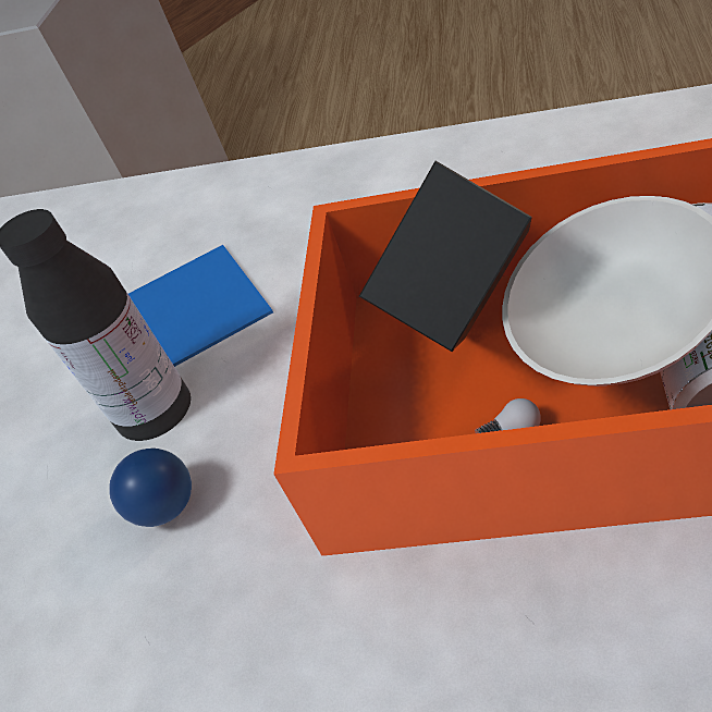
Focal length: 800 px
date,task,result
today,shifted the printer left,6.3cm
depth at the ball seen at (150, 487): 42.6cm
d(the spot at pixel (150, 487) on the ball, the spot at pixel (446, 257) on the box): 19.5cm
